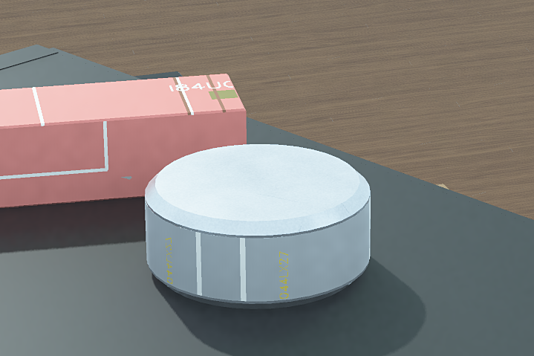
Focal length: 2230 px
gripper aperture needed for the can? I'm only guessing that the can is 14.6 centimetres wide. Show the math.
Depth ≈ 83.2 cm
Opposite edges: (145, 226), (370, 226)
Span in the image = 370 - 145 = 225 px
True span = depth · span in the image / focal length = 83.2 · 225 / 2230 = 8.4 cm
